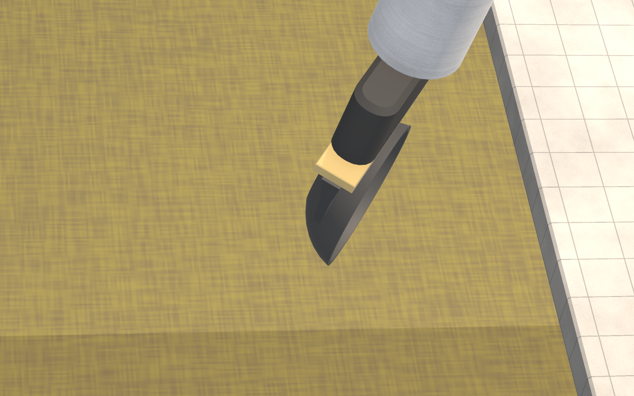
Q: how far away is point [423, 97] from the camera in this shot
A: 108.7 in.
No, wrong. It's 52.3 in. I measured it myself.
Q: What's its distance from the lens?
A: 52.3 in.
